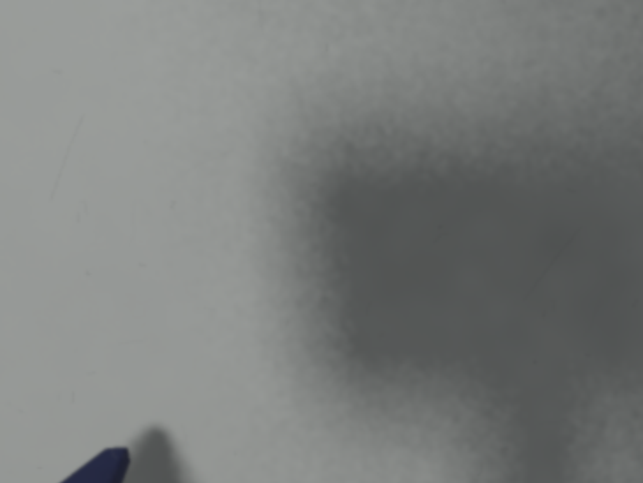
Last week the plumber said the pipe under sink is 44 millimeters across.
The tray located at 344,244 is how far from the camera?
100 millimeters
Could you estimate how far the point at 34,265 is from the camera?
102 millimeters
